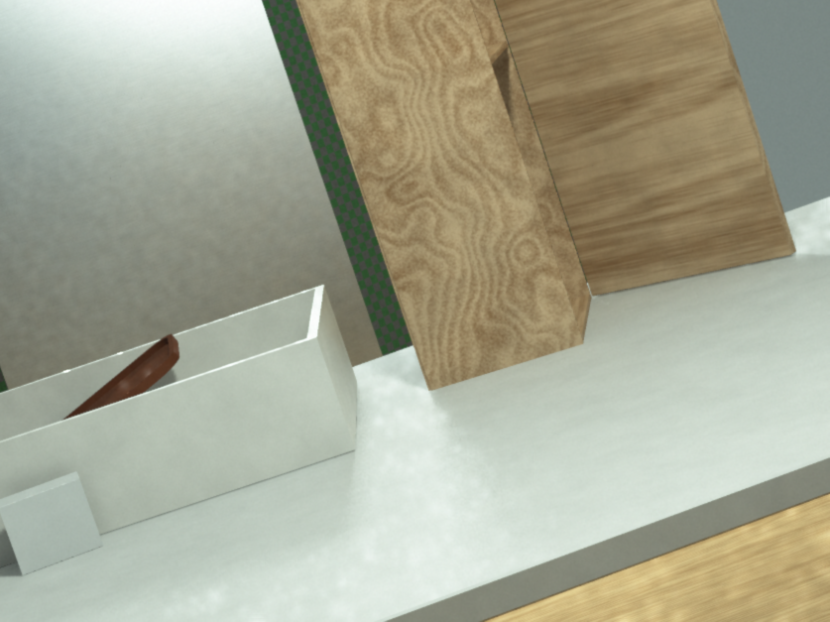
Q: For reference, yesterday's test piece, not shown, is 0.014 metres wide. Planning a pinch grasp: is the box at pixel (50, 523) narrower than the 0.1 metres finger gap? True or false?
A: true
